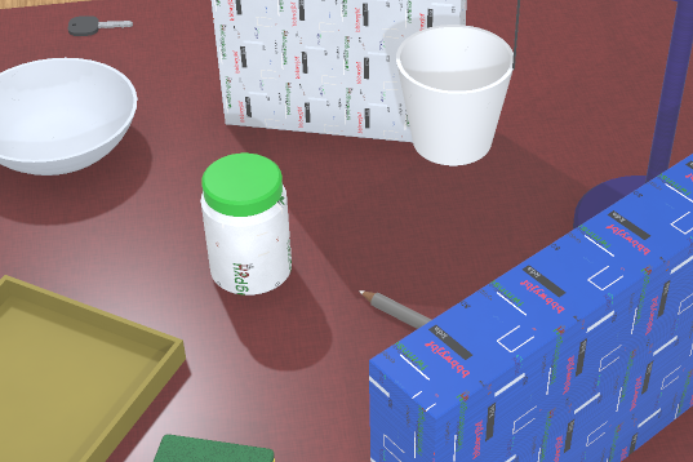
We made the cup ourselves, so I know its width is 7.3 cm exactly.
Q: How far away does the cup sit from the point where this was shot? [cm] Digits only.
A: 97.9
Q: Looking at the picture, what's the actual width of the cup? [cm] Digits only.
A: 7.3
